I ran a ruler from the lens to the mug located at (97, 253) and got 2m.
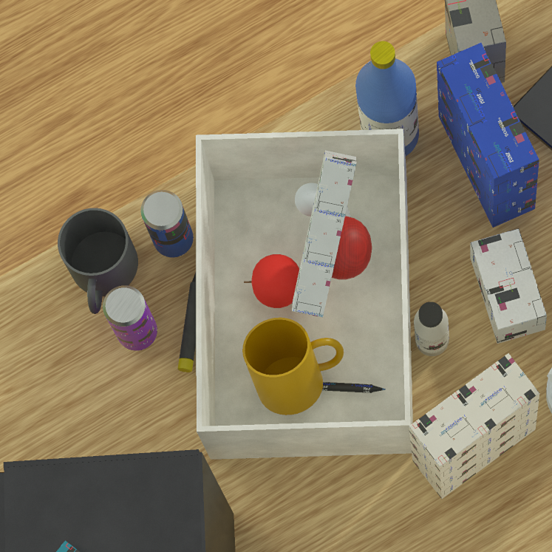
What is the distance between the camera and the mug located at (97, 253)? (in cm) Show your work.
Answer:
Distance: about 200.0 cm (your figure)
So the depth is 200.0 cm.
